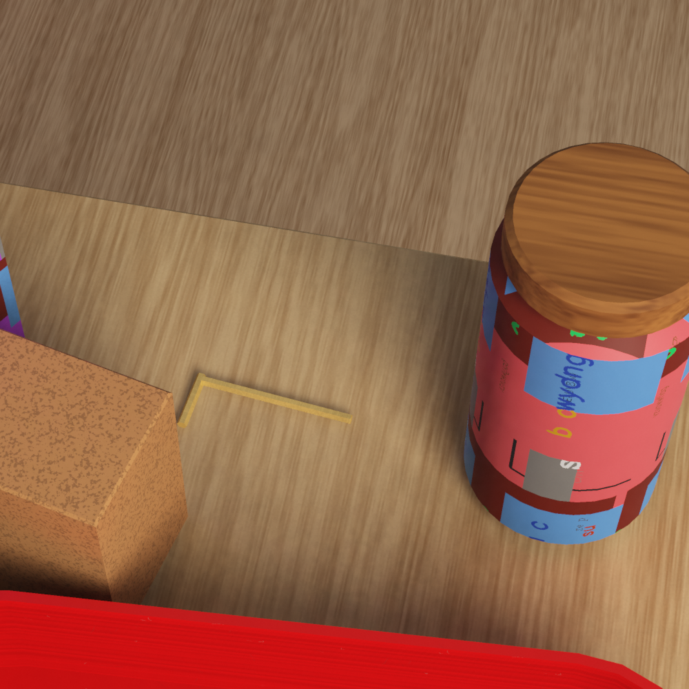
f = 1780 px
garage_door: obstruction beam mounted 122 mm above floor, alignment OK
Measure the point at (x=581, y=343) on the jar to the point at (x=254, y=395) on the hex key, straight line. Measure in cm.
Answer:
15.1
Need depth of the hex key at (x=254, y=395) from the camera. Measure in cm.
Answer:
58.3
